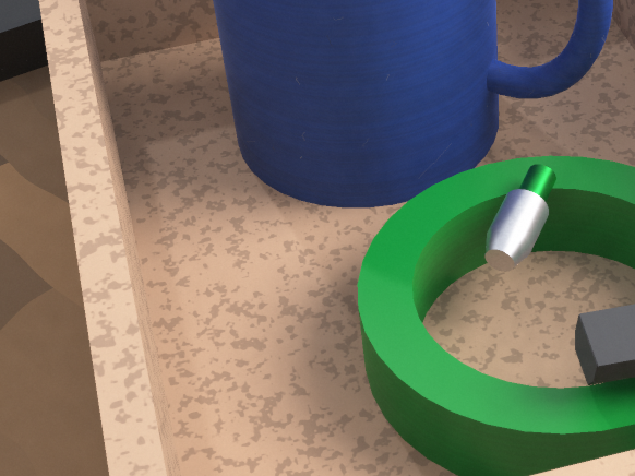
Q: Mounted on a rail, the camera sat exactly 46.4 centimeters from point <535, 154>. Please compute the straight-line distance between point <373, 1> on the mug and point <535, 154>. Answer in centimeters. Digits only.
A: 8.9
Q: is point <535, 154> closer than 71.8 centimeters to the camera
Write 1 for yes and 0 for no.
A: 1
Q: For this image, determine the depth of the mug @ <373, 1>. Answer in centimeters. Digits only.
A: 40.4
